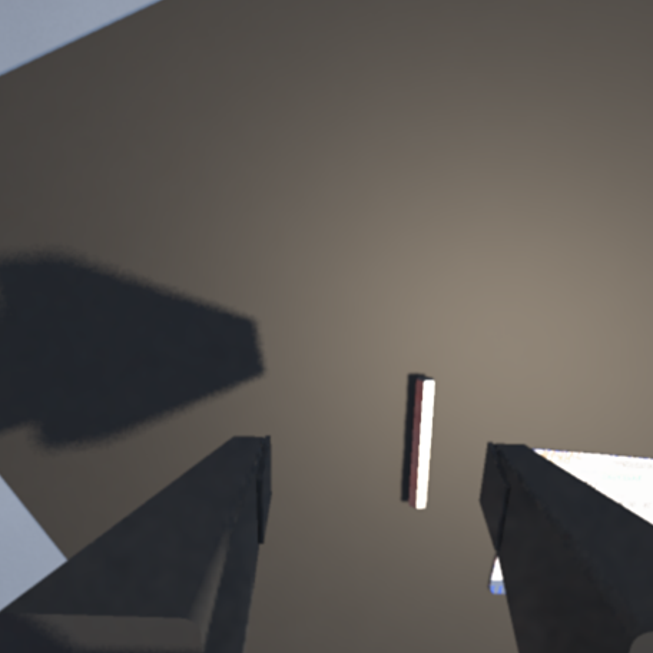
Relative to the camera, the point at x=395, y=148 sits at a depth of 7 in.
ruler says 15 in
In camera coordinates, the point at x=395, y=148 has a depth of 15 in.
